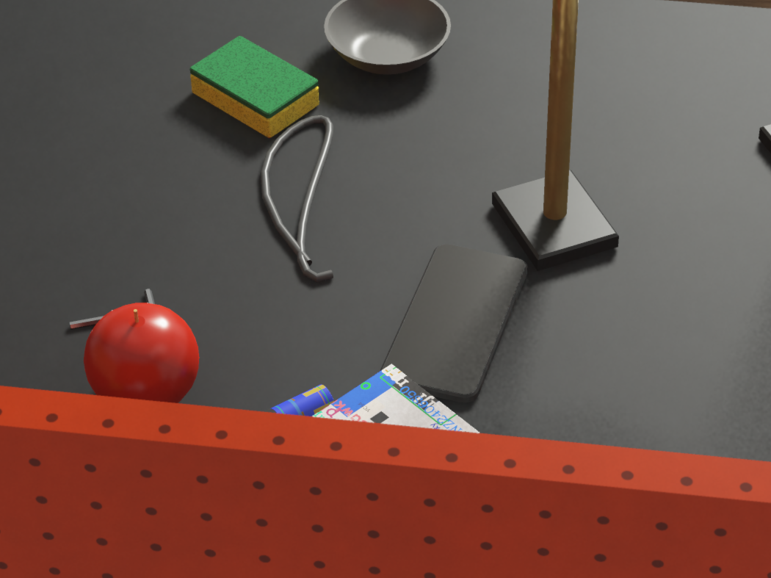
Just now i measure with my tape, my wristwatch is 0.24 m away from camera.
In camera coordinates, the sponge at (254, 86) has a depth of 1.8 m.
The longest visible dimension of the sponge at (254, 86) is 0.1 m.
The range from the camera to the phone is 1.6 m.
